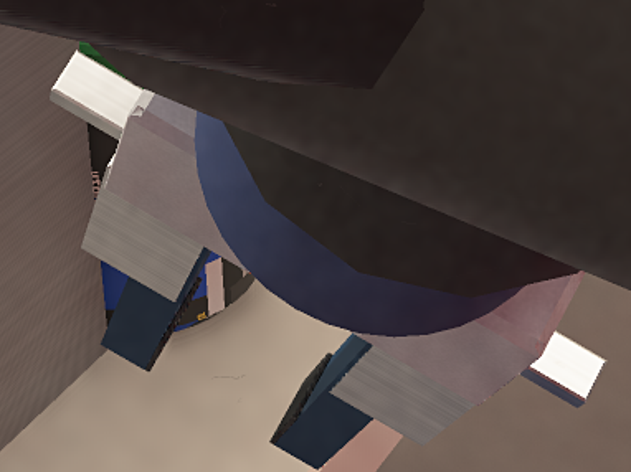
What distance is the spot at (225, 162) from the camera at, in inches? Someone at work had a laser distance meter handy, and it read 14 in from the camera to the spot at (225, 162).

14

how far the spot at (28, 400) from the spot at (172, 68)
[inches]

17.7

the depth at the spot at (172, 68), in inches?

10.9

